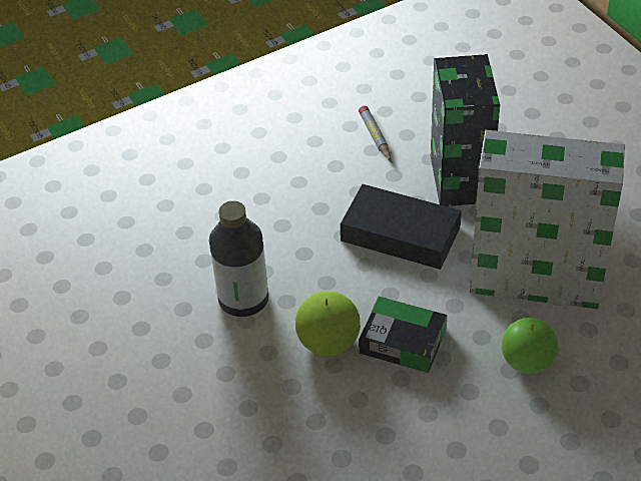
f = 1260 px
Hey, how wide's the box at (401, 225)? Looks like 0.08 m.
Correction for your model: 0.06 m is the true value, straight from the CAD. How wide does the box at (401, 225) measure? 0.06 m
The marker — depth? The camera is 1.28 m from the marker.
